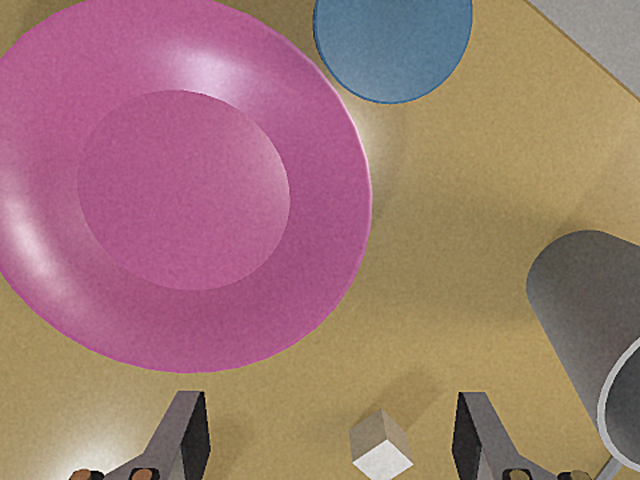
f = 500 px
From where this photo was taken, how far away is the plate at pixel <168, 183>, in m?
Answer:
approx. 0.252 meters
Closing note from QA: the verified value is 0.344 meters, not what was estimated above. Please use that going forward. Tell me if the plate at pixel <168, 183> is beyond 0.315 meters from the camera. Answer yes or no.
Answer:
yes
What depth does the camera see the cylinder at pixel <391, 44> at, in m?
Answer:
approx. 0.265 meters
